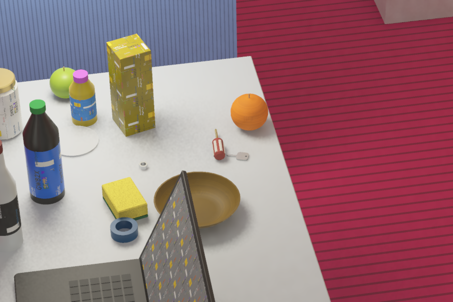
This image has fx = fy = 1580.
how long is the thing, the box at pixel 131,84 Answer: 0.2 meters
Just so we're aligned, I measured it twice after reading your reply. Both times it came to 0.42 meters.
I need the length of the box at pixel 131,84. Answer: 0.42 meters
